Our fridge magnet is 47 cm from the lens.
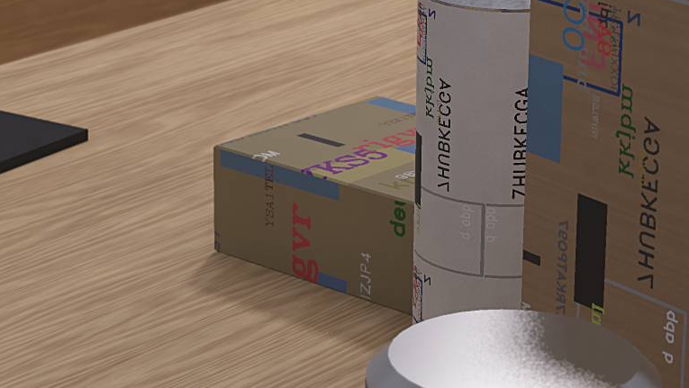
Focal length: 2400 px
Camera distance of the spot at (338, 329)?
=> About 80.4 cm.
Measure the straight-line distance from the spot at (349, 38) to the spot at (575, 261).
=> About 63 cm.
